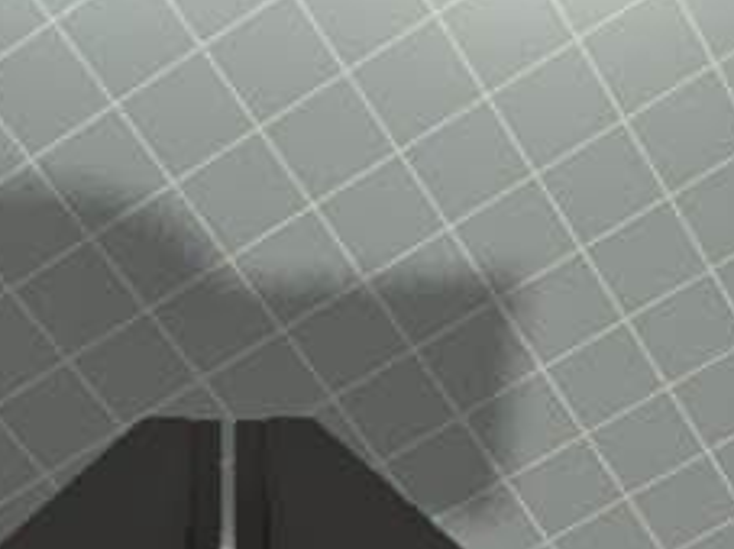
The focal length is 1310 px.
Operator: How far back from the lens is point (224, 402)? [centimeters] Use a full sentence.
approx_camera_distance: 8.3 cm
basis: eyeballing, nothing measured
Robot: Along the camera's viewing axis, point (224, 402) is 11.7 cm out.
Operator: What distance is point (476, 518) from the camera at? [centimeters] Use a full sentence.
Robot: Measured from the camera, point (476, 518) is 12.7 cm away.
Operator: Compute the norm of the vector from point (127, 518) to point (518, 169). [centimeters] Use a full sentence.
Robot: Measured in 3D, the distance from point (127, 518) to point (518, 169) is 5 cm.
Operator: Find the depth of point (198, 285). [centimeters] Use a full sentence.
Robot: The range from the camera to point (198, 285) is 11.2 cm.
